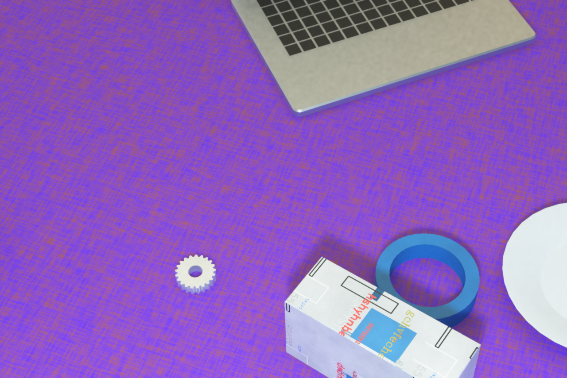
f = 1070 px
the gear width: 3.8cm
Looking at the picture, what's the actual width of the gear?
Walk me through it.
Real span = 3.8 cm (your figure)
No estimate is needed, so the answer is 3.8 cm.
